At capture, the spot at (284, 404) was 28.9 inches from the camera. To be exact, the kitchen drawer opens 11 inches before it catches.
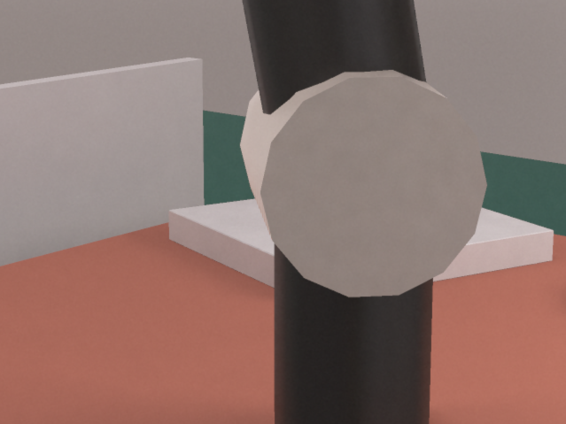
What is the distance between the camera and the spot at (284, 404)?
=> From what you told me, 28.9 inches.
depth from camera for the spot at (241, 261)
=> It's 48.8 inches away.
